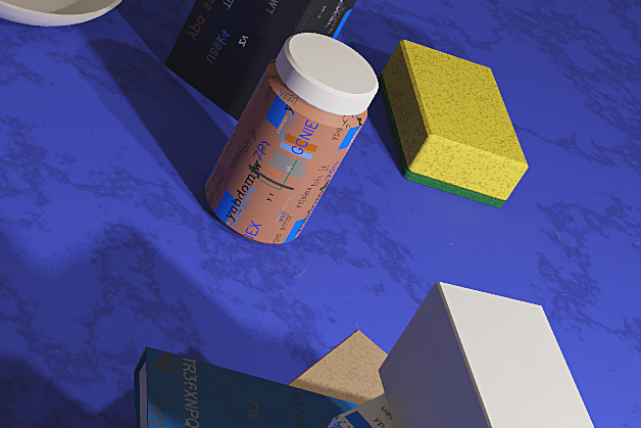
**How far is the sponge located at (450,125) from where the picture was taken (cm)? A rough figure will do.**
95 cm.

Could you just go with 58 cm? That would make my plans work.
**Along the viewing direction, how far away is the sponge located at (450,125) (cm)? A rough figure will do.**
95 cm.

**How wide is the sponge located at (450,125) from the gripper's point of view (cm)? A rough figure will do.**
10 cm.

